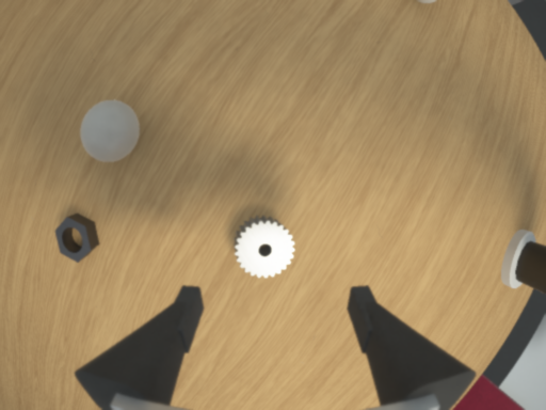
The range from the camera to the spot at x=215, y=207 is 19.4 cm.
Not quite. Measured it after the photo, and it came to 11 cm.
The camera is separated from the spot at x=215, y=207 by 11 cm.
